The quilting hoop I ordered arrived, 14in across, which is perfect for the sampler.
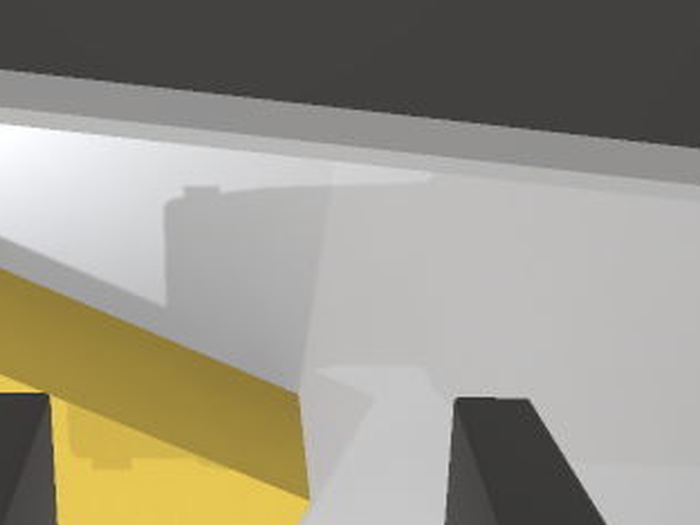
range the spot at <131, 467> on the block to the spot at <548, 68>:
34.6in
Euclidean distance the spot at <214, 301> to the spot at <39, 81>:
1.8in
